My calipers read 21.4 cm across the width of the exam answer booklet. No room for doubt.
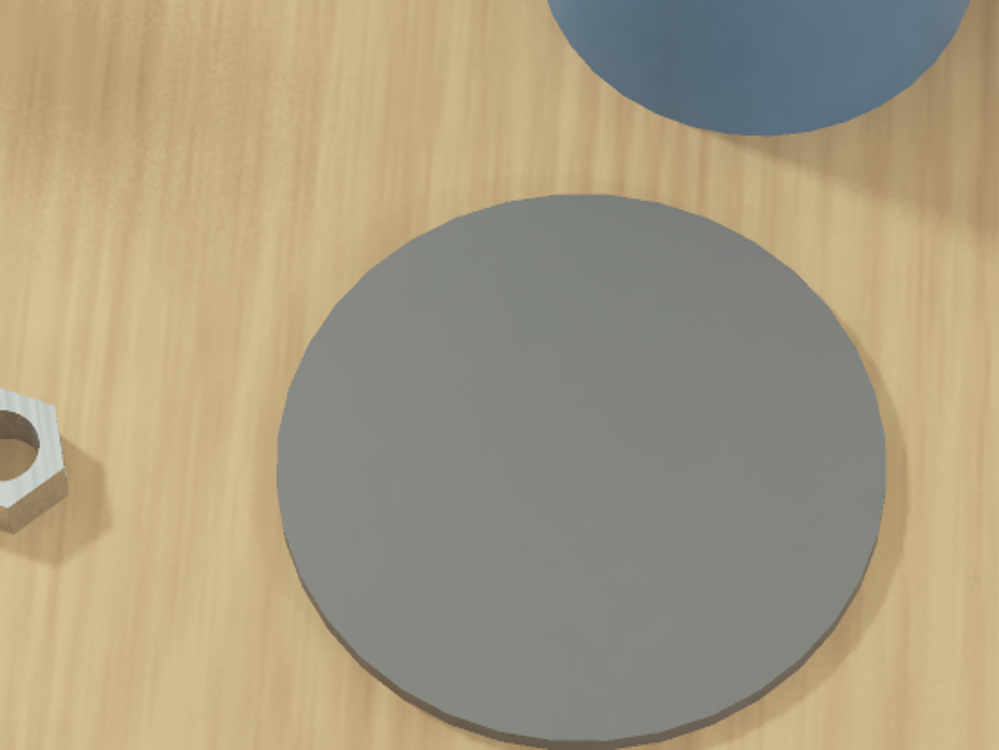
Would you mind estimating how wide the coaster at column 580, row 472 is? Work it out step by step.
Depth ≈ 86.9 cm
Endpoints: (277, 472), (886, 472)
Size in the image = 886 - 277 = 609 px
Focal length ≈ 5410 px
Physical size = depth · size in the image / focal length = 86.9 · 609 / 5410 = 9.8 cm
